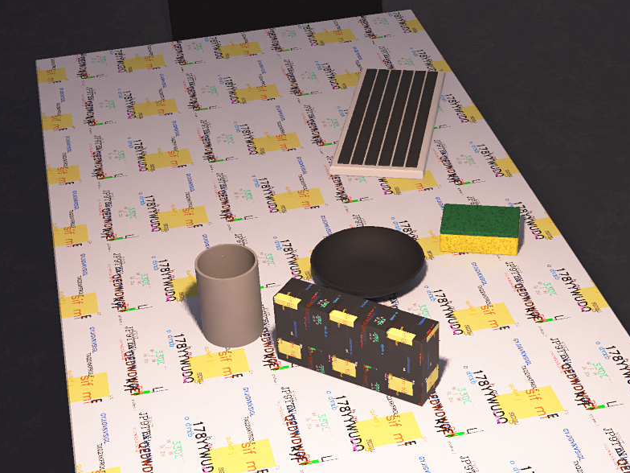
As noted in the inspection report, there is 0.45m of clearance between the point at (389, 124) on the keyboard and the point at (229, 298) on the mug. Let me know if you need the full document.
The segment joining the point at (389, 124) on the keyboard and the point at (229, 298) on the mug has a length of 0.45m.
